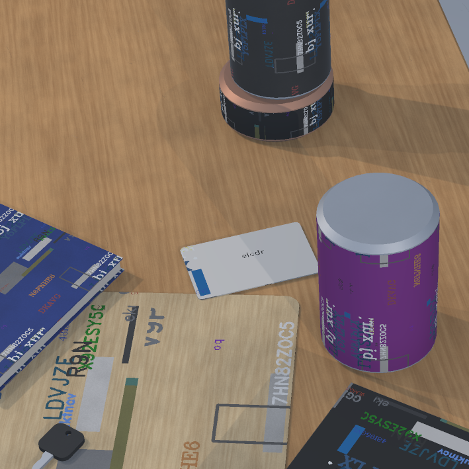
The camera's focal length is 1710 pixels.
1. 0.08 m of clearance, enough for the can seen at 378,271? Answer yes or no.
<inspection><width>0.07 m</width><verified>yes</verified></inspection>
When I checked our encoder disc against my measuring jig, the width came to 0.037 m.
yes
